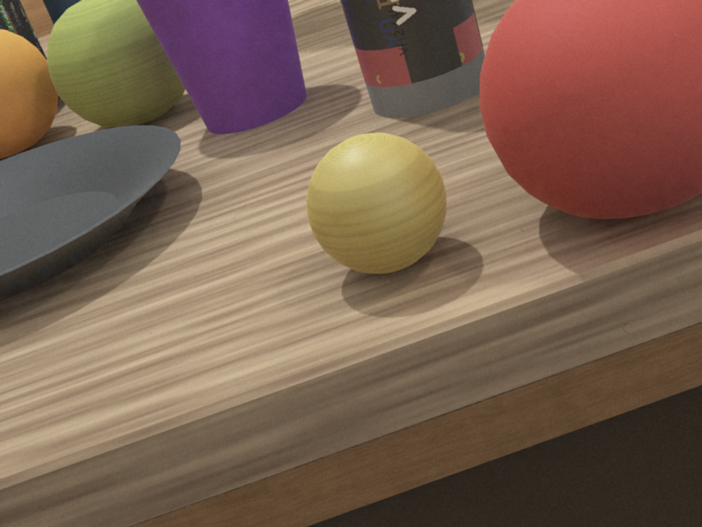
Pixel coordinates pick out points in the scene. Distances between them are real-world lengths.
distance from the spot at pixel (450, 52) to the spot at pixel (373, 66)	3.4 centimeters
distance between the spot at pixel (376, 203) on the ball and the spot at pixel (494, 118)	4 centimeters
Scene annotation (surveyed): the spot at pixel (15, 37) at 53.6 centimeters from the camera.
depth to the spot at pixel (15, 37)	53.6 centimeters
